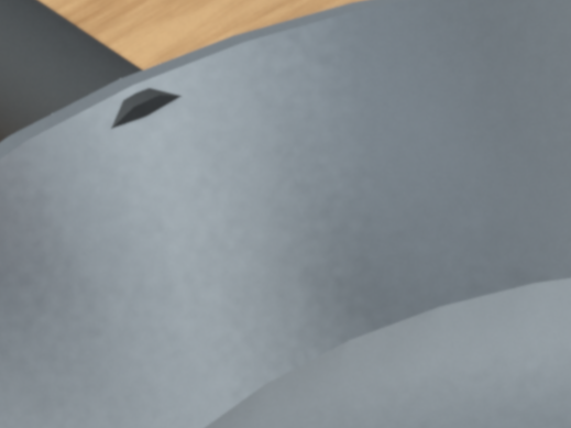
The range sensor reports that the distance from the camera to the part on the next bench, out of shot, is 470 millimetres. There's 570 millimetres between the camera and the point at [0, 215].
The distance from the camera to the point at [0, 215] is 570 millimetres.
